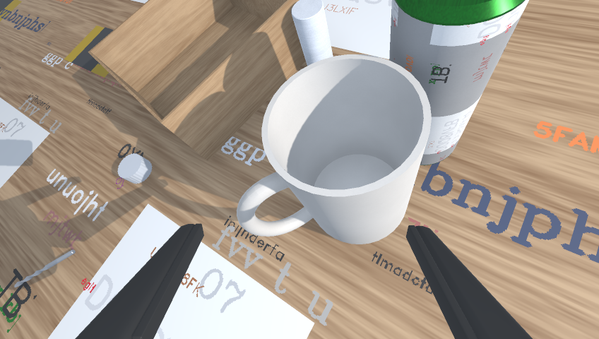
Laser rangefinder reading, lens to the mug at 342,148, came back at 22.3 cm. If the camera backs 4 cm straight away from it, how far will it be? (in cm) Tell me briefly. That comes to 26.3 cm.
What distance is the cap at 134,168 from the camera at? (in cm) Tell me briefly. 27.4 cm from the camera.
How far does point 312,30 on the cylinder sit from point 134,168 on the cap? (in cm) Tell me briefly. Straight line: 21.2 cm.
